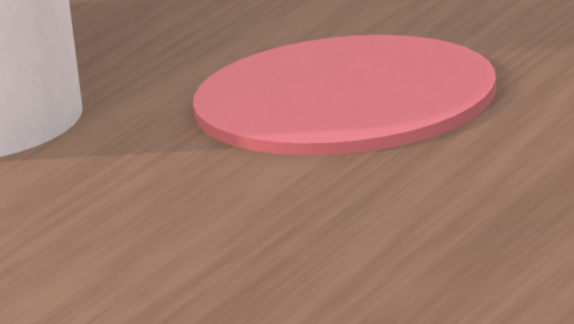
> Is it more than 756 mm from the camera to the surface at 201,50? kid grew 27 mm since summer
yes
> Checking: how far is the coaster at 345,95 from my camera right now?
1125 mm
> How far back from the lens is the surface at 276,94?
1132 mm
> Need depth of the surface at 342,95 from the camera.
1125 mm
